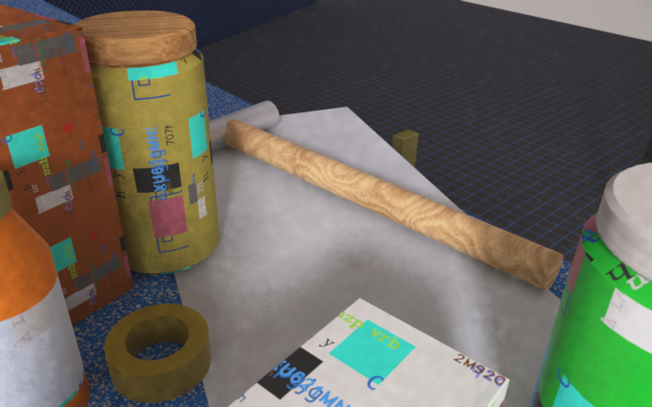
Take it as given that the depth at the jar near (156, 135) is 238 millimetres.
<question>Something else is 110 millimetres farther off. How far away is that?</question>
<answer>Going by the figure you gave, it's 348 millimetres.</answer>
